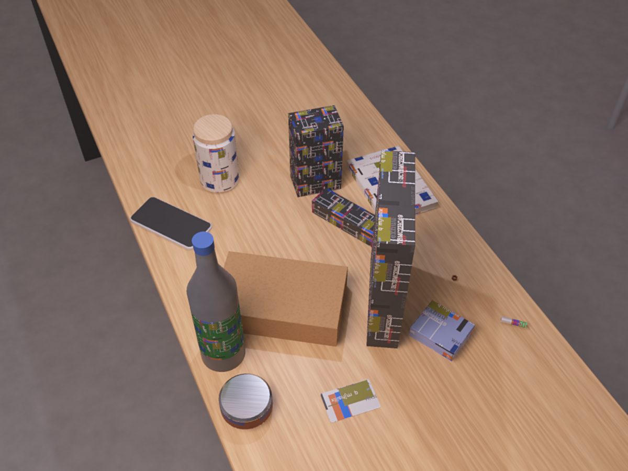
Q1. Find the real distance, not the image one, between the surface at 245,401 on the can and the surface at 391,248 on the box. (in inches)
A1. 13.5

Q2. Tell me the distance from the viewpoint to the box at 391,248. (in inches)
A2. 40.6

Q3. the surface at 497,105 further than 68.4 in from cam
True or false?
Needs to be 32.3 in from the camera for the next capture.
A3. True.

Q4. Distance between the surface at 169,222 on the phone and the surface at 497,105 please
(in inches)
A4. 69.3

